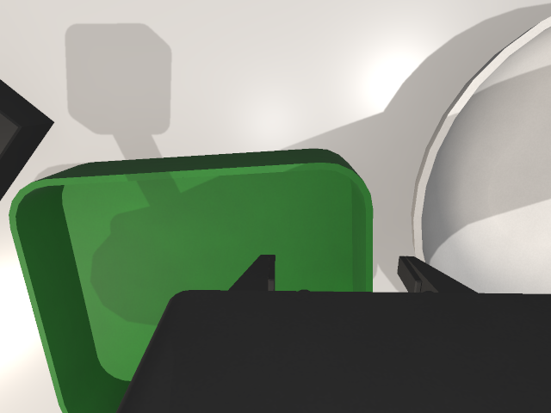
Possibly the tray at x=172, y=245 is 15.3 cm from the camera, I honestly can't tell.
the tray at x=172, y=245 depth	20.2 cm.
